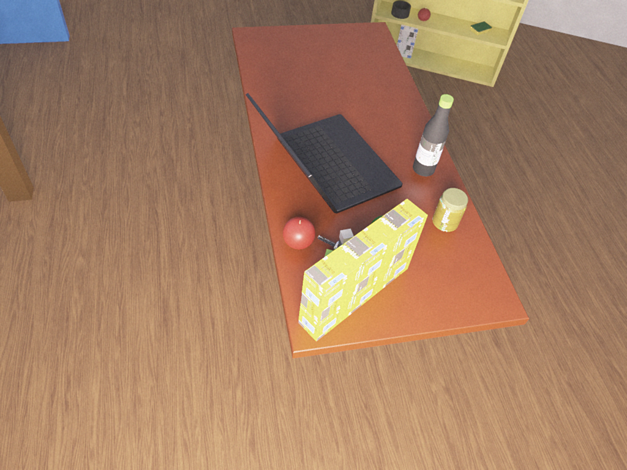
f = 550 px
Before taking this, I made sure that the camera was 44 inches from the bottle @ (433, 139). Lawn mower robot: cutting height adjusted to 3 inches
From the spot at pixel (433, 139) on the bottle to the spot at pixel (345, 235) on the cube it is 12 inches.
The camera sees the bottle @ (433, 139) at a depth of 44 inches.
